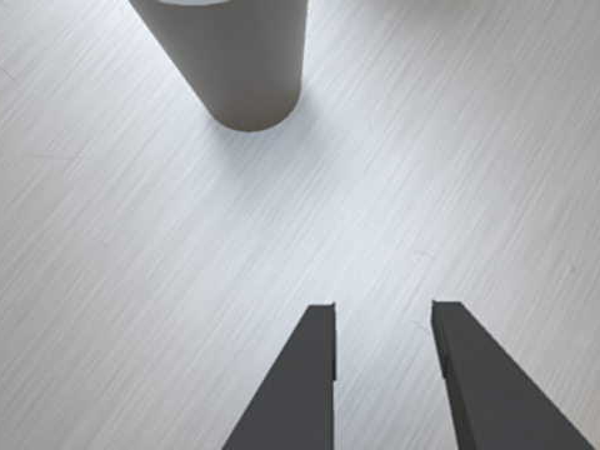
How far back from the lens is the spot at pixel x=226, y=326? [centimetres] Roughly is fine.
Around 24 cm
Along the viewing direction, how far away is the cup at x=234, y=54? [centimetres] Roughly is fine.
Around 19 cm
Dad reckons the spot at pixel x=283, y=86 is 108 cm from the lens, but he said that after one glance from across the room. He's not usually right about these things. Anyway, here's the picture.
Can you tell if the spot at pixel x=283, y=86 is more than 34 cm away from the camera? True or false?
False
